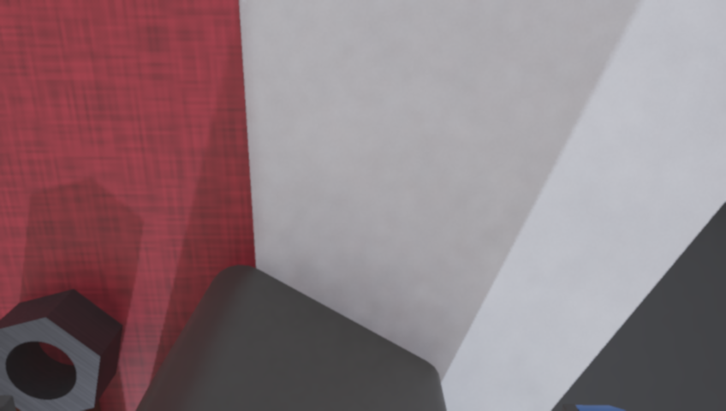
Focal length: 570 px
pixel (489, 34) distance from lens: 18.1 cm
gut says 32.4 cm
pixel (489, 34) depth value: 18.1 cm
